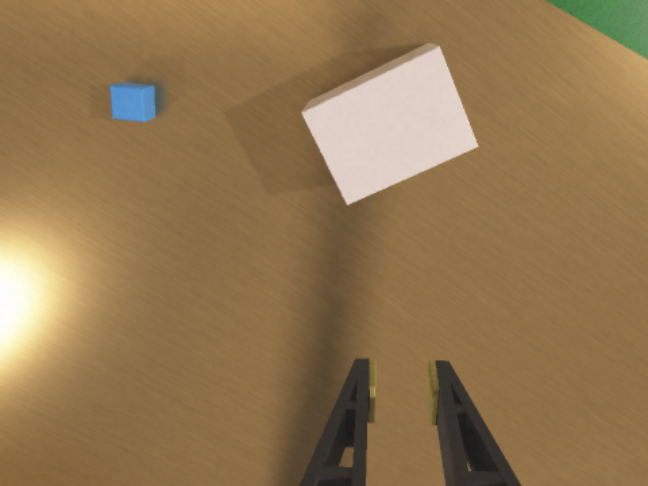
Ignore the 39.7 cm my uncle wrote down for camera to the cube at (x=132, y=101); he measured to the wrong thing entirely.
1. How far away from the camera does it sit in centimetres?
Maybe 30.9 cm.
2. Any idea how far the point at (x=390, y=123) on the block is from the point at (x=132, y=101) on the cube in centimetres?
It's about 14.5 cm.
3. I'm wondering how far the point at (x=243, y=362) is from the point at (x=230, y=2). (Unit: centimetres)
23.6 cm
